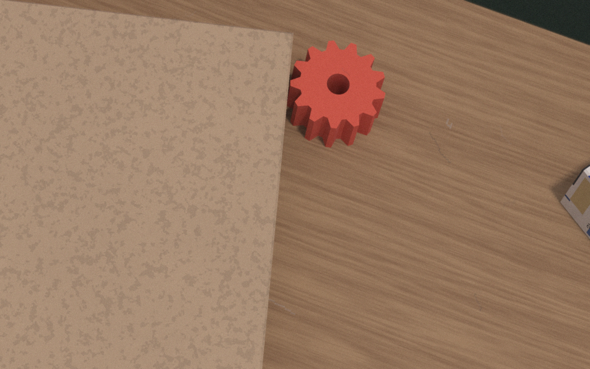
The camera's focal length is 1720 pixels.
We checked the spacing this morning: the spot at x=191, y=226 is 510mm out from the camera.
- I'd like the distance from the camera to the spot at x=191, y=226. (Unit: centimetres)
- From what you told me, 51 cm.
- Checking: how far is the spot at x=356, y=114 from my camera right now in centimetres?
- 53.3 cm.
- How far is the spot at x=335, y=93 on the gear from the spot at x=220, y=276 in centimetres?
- I get 8.1 cm.
